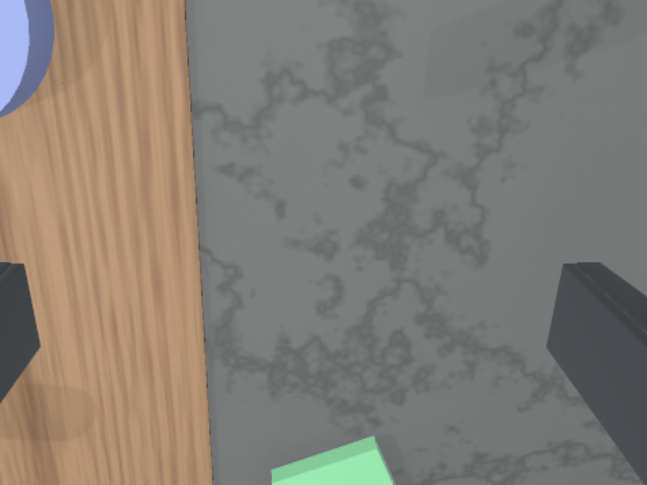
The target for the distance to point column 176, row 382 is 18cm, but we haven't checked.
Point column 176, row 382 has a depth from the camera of 21.3cm.
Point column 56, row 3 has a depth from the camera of 15.7cm.
